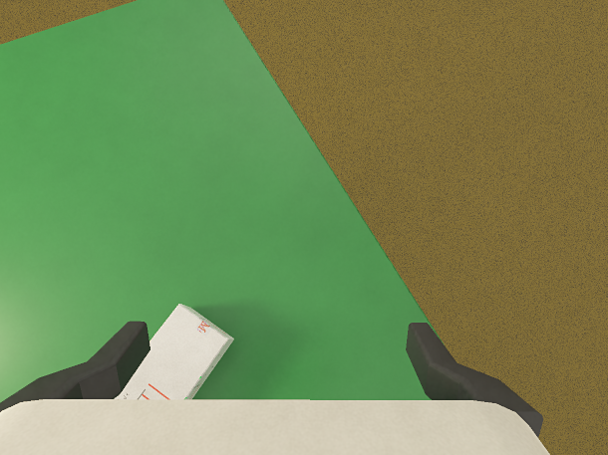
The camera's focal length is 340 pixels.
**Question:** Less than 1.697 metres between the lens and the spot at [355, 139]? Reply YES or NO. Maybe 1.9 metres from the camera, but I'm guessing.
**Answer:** YES.

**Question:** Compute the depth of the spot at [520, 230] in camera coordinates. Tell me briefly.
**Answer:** Somewhere near 1.316 metres.

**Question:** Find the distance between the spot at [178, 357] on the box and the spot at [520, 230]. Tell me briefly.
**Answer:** Somewhere around 1.422 metres.

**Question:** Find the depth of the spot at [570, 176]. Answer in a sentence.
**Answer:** It's about 1.405 metres away.

